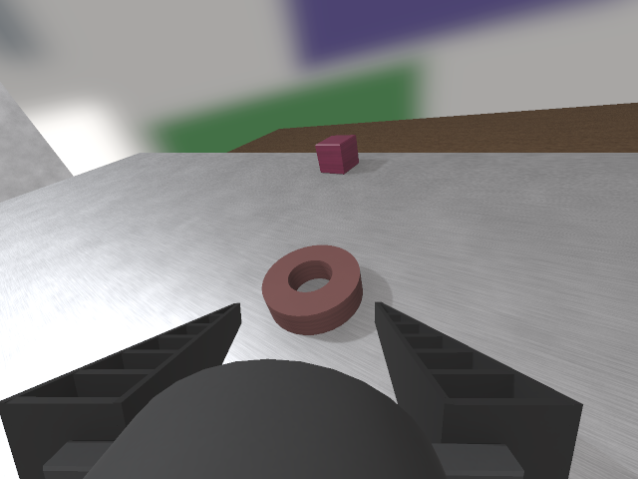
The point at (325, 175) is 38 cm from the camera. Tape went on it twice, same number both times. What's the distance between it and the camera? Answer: 38 cm
